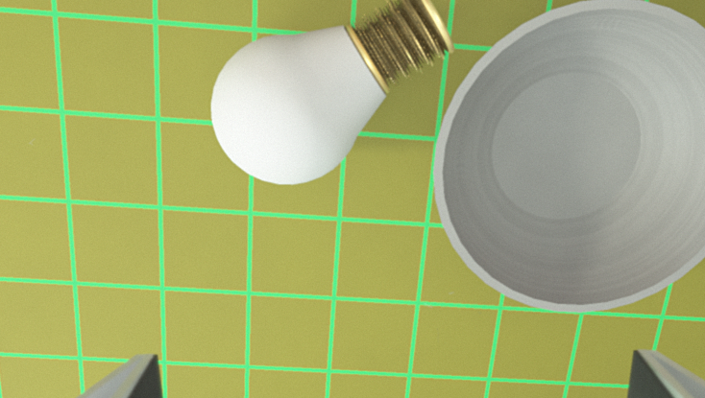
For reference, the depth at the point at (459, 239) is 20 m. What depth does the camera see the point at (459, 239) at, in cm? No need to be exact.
I think there's been a mix-up: it looks like 20 cm, not 20 m.
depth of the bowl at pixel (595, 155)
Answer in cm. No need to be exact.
Approx. 22 cm
